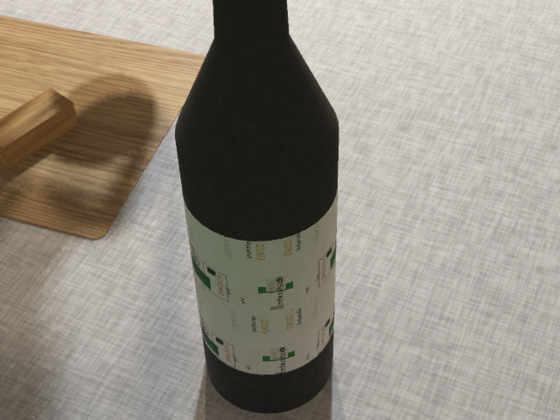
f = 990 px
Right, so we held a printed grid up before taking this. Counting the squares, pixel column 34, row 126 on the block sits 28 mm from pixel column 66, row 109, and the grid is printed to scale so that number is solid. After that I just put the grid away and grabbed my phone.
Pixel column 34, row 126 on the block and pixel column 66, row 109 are 28 mm apart.
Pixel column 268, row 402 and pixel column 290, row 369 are 31 mm apart.
